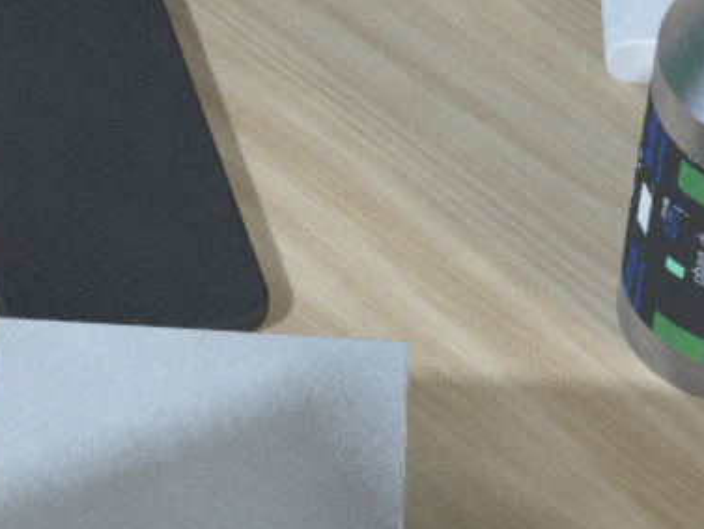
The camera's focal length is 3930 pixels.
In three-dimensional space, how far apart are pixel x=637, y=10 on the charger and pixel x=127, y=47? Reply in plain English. Straight line: 5.8 in.
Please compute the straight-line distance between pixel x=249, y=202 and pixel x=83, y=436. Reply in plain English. 7 in or so.
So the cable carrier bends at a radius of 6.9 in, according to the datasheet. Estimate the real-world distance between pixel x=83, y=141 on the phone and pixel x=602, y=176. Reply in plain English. 5.8 in or so.
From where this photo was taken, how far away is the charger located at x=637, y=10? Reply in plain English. Roughly 44.8 in from the viewpoint.
